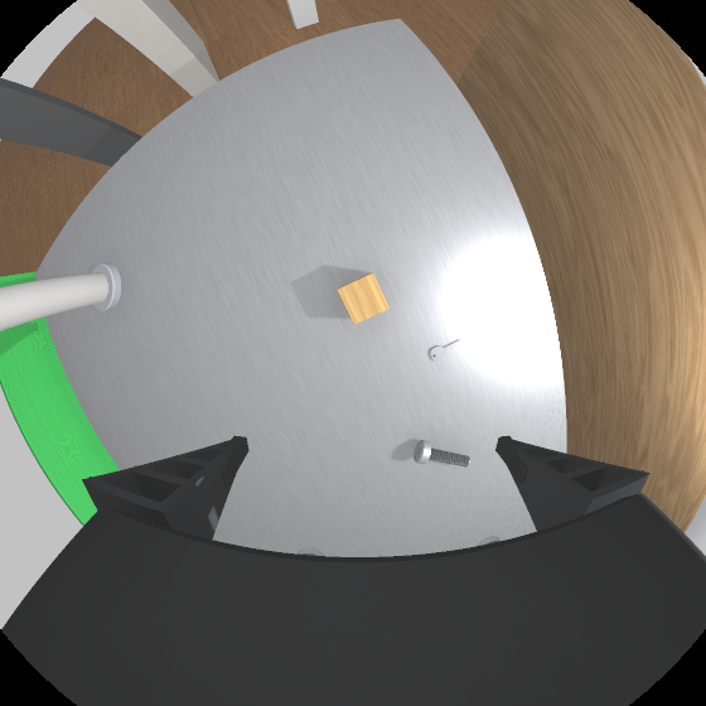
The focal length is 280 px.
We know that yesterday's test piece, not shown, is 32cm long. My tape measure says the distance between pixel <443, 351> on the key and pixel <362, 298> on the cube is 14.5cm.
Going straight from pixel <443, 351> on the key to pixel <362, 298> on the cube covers 14.5cm.
